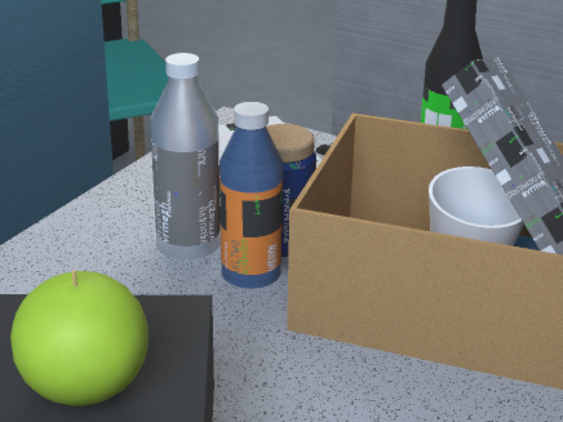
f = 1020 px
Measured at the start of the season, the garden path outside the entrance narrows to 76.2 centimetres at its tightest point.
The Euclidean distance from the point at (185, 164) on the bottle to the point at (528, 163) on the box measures 30.3 centimetres.
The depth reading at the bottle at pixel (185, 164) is 92.7 centimetres.
